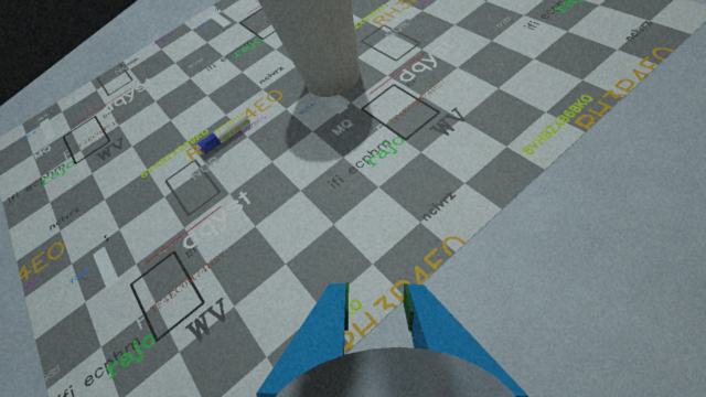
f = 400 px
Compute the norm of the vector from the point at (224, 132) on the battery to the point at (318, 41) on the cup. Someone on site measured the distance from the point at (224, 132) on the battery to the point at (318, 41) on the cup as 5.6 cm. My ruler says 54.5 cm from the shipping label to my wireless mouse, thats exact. 5.6 cm
